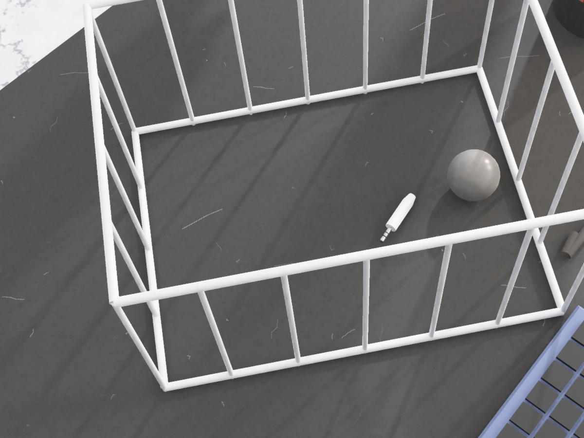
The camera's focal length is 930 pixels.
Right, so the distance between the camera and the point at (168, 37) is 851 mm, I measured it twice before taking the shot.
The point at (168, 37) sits 851 mm from the camera.
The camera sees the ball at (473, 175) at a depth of 875 mm.
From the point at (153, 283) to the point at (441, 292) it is 286 mm.
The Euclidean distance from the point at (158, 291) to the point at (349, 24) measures 480 mm.
